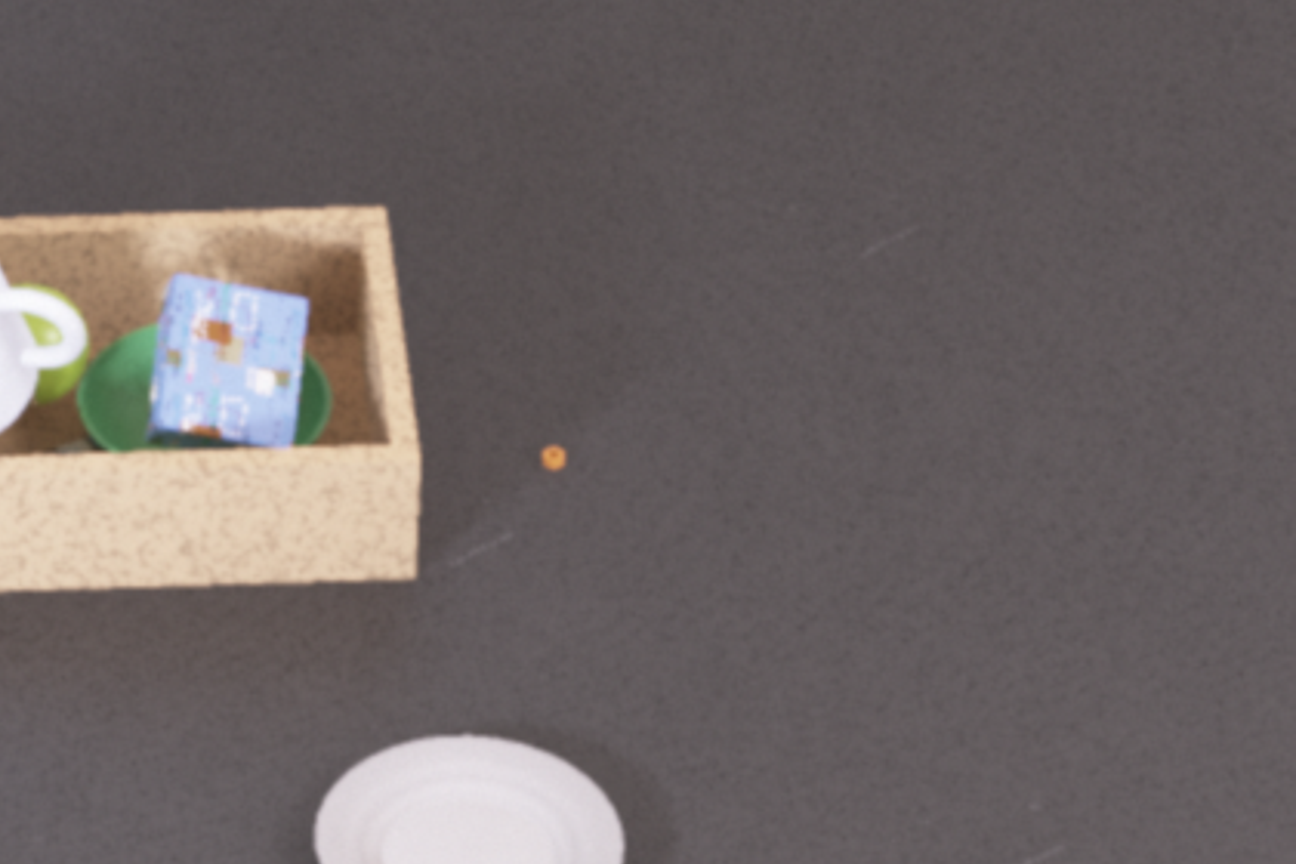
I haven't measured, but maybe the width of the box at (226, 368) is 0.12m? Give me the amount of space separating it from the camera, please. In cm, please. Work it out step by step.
True size ≈ 7.1 cm
Endpoints: (155, 359), (296, 375)
Size in pixels = √((296 − 155)² + (375 − 359)²) = 142 px
Focal length ≈ 6880 px
Distance from the camera = focal length × true size ÷ size in pixels = 6880 × 7.1 ÷ 142 = 344.0 cm
